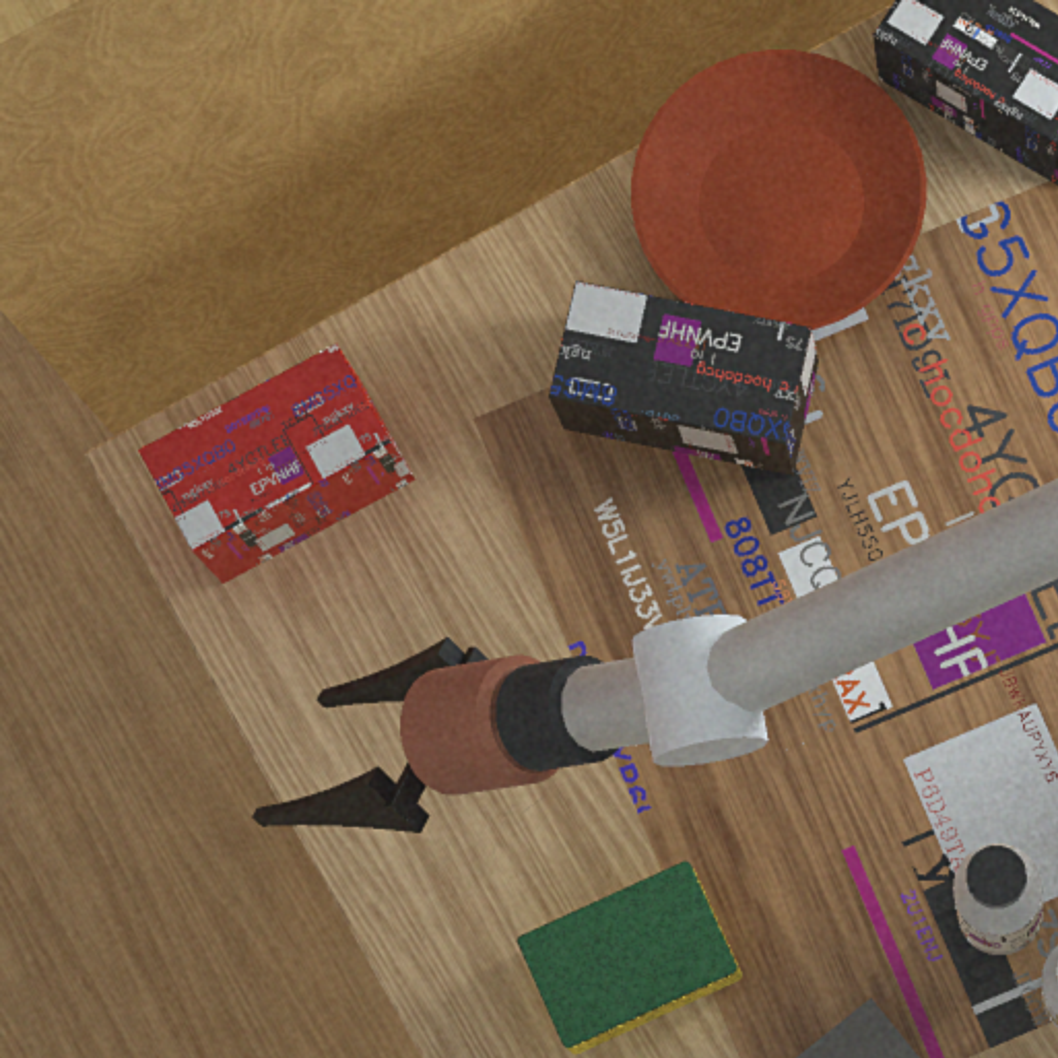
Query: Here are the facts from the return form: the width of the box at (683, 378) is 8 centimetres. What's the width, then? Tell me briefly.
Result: 8 centimetres wide.
